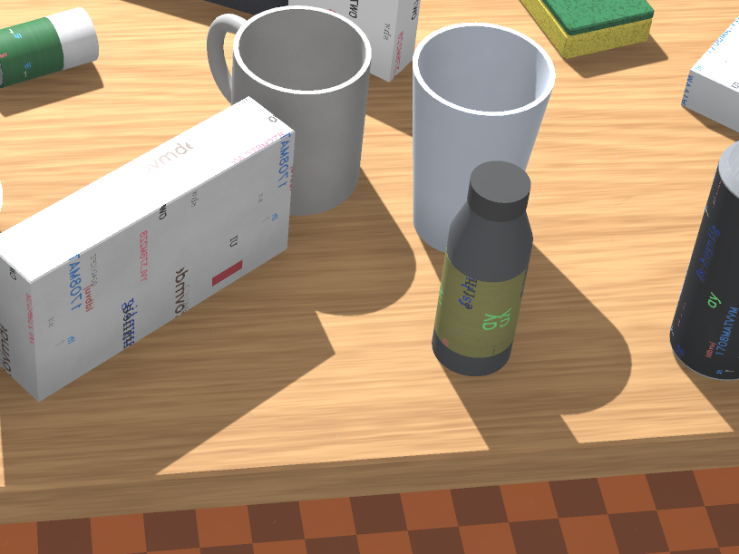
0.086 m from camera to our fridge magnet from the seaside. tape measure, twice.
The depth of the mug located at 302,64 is 1.091 m.
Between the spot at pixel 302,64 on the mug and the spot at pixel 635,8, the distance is 0.234 m.
